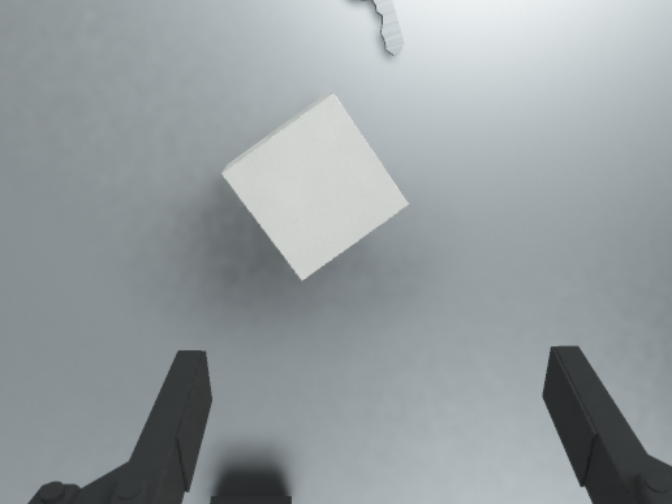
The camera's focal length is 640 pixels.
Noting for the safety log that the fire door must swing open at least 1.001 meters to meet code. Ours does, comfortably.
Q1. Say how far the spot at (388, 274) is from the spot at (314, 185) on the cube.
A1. Estimated: 0.071 meters.

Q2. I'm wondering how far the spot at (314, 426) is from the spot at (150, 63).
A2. Roughly 0.163 meters.

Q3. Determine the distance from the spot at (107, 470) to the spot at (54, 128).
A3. Roughly 0.143 meters.

